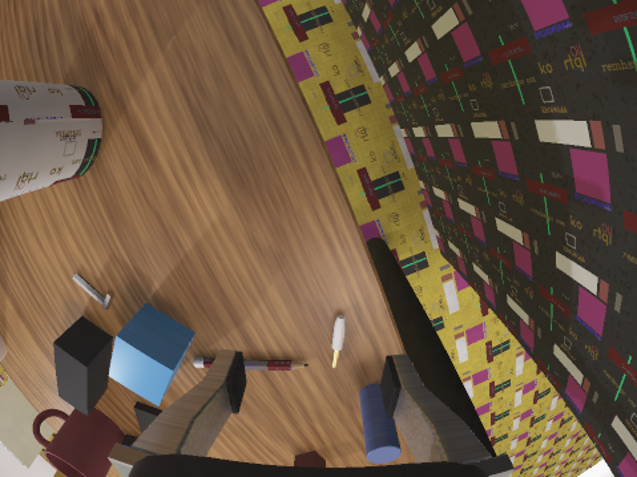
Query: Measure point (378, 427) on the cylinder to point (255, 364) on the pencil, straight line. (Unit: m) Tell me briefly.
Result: 0.097 metres
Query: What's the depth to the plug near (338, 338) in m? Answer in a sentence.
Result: The plug near (338, 338) sits about 0.193 metres away.
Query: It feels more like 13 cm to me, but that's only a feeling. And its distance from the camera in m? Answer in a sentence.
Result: That's 0.193 metres.
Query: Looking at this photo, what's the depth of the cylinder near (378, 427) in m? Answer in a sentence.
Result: Its depth is about 0.175 metres.
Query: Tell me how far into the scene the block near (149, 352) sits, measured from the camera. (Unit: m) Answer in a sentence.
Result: It's 0.162 metres away.
